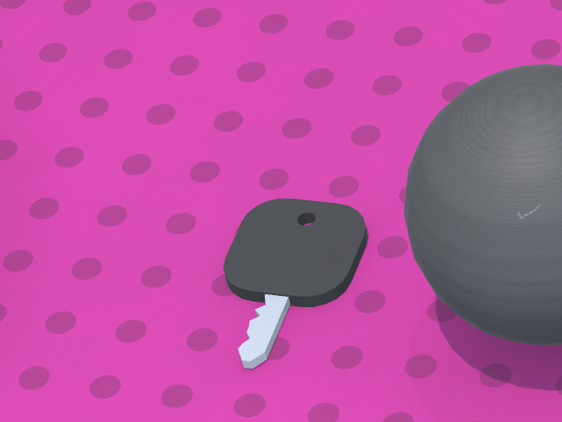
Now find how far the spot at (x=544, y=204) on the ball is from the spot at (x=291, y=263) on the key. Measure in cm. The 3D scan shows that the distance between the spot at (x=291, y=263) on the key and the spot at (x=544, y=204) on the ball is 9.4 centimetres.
9.4
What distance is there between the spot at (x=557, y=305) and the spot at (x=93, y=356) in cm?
12.3
